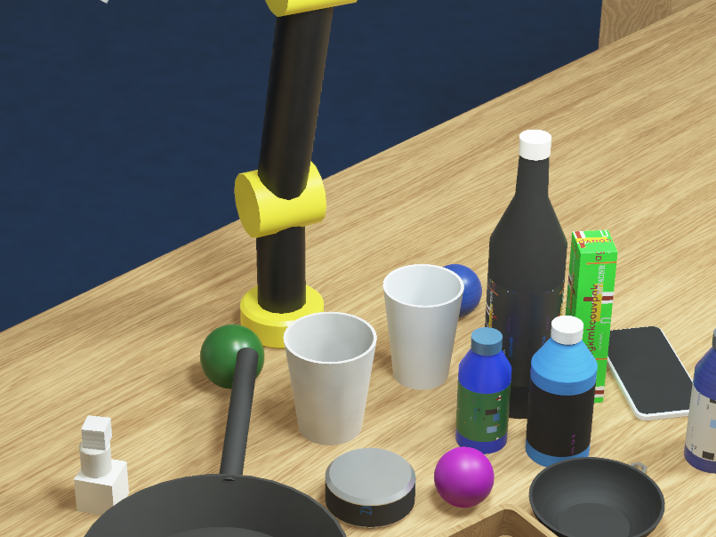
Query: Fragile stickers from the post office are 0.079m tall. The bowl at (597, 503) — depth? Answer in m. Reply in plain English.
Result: Along the camera's viewing axis, the bowl at (597, 503) is 1.66m out.
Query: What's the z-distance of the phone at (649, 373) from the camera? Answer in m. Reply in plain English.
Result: The depth of the phone at (649, 373) is 1.84m.
